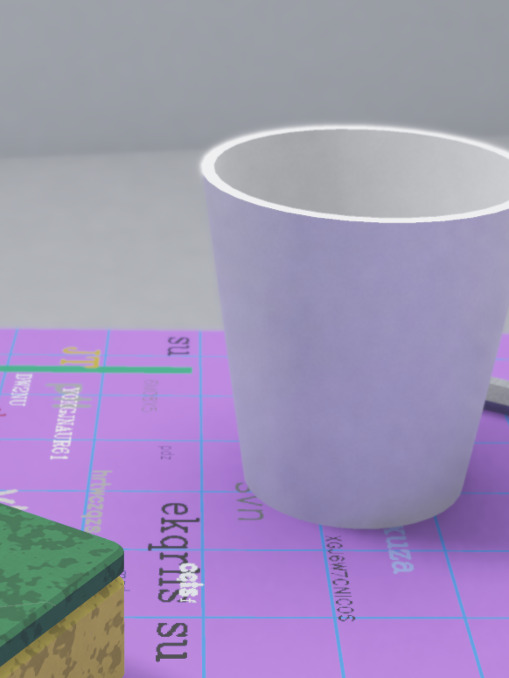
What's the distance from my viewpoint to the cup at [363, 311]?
34 centimetres

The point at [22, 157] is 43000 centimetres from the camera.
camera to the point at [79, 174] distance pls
293.1 centimetres

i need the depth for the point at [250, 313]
35.5 centimetres

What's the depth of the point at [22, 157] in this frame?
It looks closer to 302.5 centimetres, so I'd double-check that 43000 centimetres.

